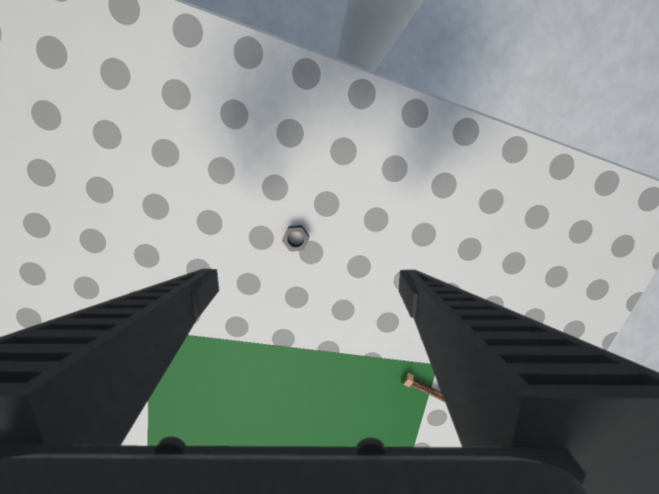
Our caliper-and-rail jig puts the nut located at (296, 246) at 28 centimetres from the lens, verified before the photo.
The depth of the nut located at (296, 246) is 28 centimetres.
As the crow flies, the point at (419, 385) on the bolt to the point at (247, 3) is 130 centimetres.
